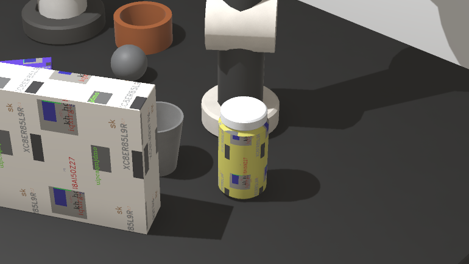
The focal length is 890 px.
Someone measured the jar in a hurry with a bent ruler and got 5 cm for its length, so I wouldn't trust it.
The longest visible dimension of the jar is 13 cm.
